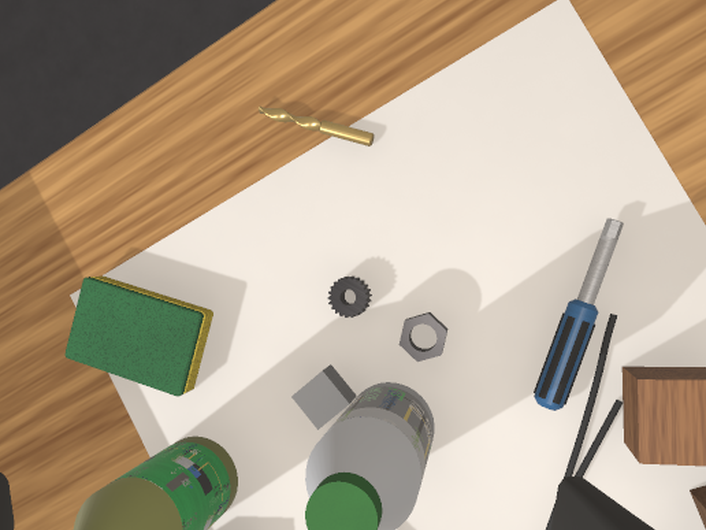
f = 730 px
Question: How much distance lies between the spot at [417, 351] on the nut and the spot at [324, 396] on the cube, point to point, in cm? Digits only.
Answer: 6

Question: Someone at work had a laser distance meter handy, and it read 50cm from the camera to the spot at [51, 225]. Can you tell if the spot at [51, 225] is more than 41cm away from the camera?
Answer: Yes.

